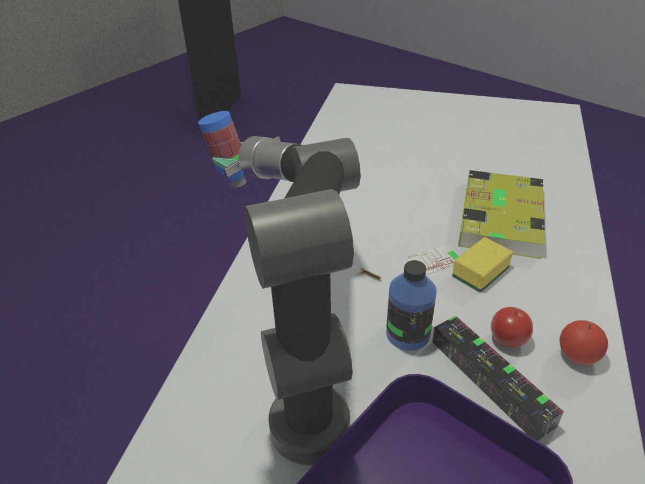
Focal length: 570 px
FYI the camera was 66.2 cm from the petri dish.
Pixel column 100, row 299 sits 229.3 cm from the camera.
